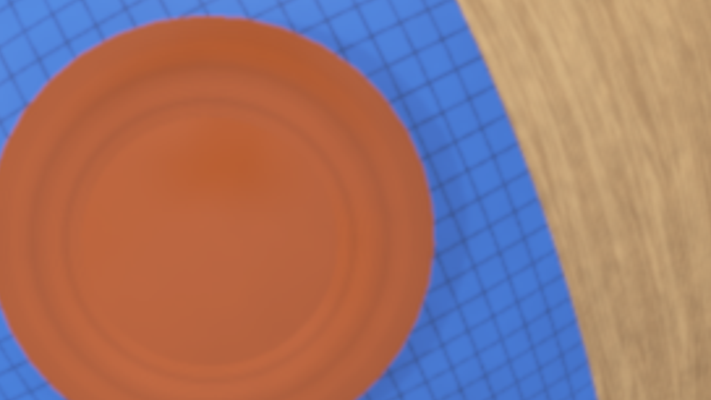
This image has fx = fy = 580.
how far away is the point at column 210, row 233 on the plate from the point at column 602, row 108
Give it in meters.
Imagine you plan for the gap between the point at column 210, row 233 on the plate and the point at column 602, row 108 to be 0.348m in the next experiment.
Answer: 1.116m
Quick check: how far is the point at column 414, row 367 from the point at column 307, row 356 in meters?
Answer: 0.076m
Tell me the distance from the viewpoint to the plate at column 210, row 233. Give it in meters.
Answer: 0.327m
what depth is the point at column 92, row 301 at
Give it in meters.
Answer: 0.318m
